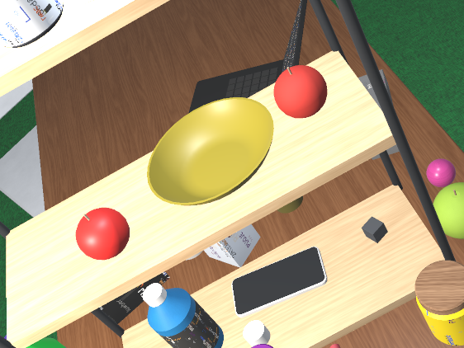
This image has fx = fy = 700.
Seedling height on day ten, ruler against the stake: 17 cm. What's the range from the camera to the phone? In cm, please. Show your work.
Actual size ~ 14.9 cm
Endpoints: (233, 299), (323, 263)
Size in the image = sqrt((323 - 233)**2 + (299 - 263)**2) = 97 px
Distance from the camera = focal length * actual size / size in the image = 700 * 14.9 / 97 = 107.5 cm
